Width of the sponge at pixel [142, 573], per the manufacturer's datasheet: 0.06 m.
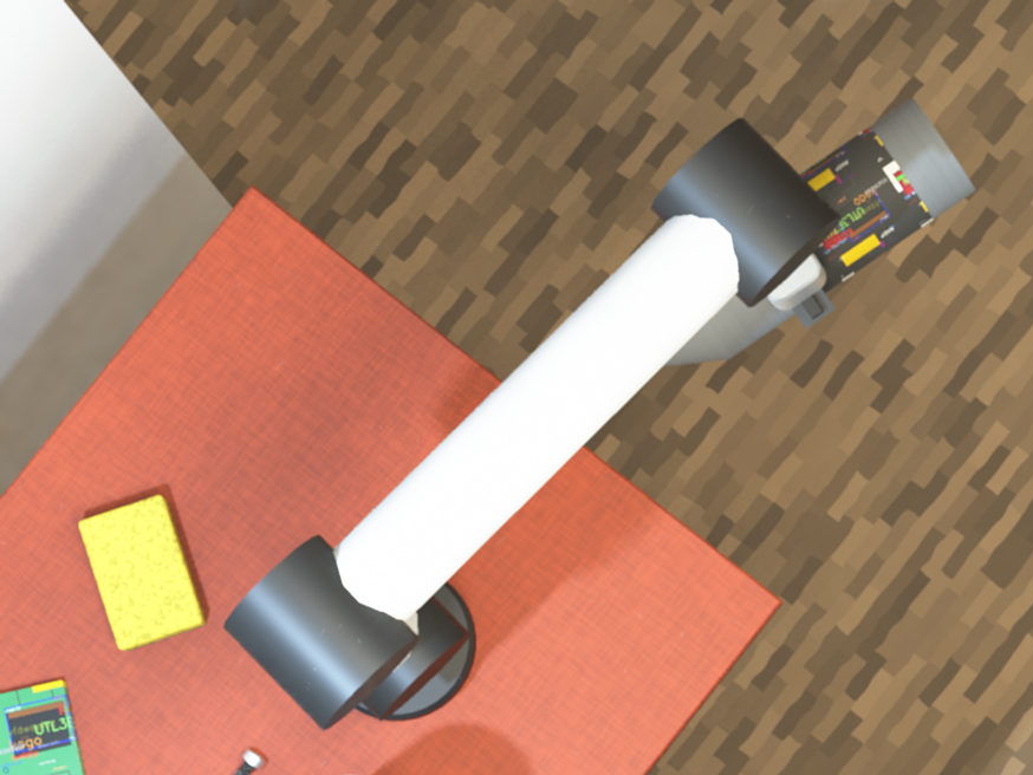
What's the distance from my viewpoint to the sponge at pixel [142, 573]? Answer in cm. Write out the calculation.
True size: about 6.0 cm (given)
Opposite edges: (100, 587), (186, 559)
Size in the image = sqrt((186 - 100)^2 + (587 - 559)^2) = 90 px
Focal length: about 5290 px
Depth = focal length * true size / size in the image = 5290 * 6.0 / 90 = 352.7 cm
